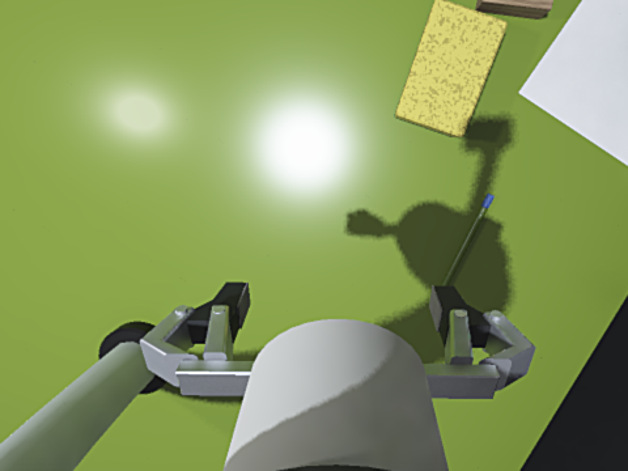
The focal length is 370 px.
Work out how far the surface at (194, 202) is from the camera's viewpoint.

42.8 cm

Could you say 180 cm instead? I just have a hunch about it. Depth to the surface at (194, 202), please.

42.8 cm

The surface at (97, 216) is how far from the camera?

45 cm

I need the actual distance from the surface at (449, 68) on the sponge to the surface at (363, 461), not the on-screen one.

32.9 cm

